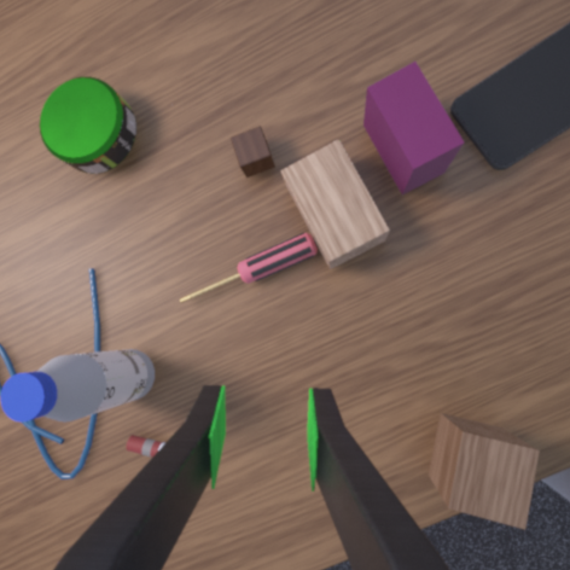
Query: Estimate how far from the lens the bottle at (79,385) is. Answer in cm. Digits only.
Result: 29.2
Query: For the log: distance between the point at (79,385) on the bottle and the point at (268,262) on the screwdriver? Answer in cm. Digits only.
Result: 17.6
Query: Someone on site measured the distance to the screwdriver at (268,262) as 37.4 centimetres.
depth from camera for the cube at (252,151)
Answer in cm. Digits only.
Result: 37.8
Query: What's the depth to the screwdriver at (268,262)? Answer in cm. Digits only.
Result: 37.4
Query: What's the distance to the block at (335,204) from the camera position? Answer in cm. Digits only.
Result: 35
